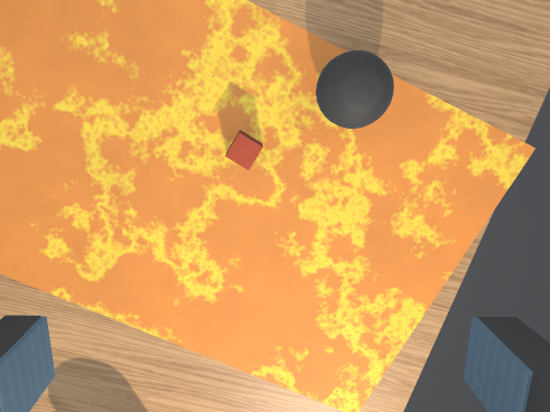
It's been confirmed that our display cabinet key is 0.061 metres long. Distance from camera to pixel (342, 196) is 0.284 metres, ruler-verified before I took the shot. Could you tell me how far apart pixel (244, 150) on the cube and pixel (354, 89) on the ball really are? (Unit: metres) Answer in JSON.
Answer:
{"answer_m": 0.073}
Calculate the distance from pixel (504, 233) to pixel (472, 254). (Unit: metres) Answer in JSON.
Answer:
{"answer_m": 0.646}
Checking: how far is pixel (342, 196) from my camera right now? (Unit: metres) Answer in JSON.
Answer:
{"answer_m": 0.284}
